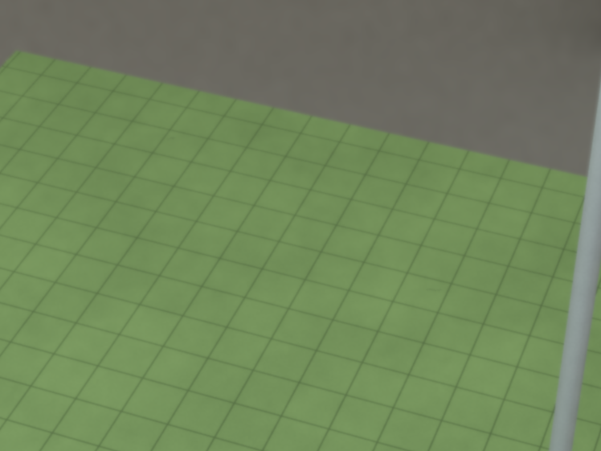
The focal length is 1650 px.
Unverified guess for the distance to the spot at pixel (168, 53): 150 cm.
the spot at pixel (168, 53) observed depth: 230 cm
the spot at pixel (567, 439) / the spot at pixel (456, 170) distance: 31.1 cm
